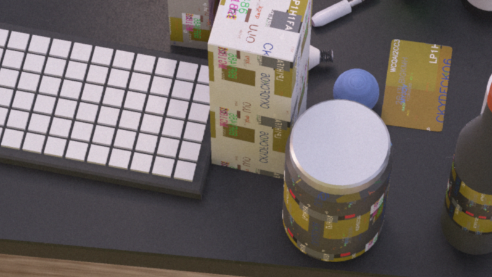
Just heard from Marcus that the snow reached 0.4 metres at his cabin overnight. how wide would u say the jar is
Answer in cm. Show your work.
Distance from the camera ≈ 152.6 cm
Edge pixels: (284, 178), (389, 182)
Size in pixels = √((389 − 284)² + (182 − 178)²) = 105 px
Focal length ≈ 1930 px
True size = distance from the camera × size in pixels / focal length = 152.6 × 105 / 1930 = 8.3 cm
